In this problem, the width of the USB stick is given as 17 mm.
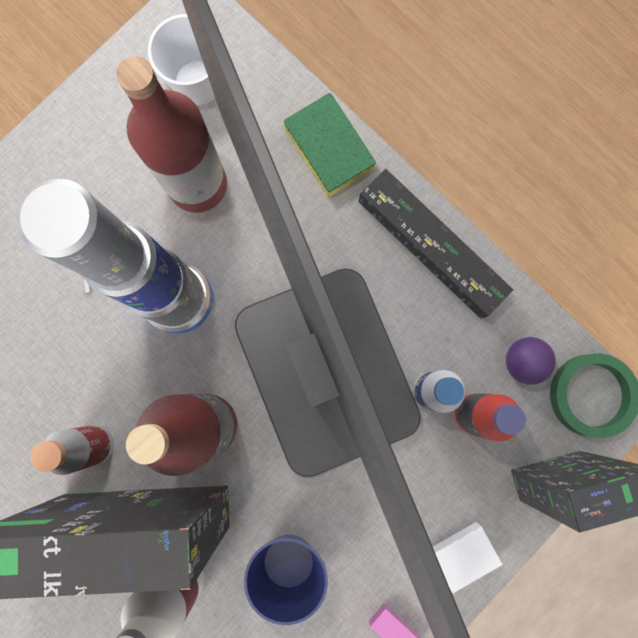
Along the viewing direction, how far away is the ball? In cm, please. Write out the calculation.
Physical span ≈ 5.5 cm
Edges: (506, 360), (555, 360)
Apparent span = 555 − 506 = 49 px
Focal length ≈ 690 px
Distance = focal length × physical span / apparent span = 690 × 5.5 / 49 = 77.4 cm
